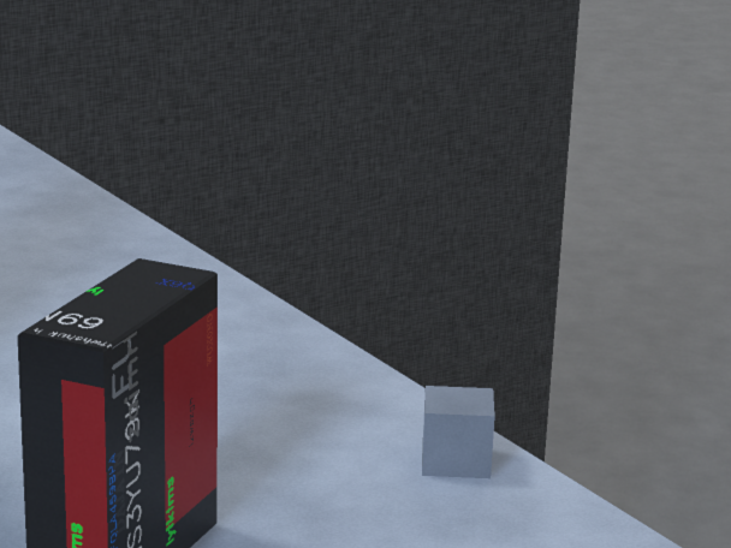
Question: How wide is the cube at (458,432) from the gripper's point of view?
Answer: 2.3 centimeters

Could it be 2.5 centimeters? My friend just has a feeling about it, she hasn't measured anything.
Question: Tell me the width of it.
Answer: 2.3 centimeters

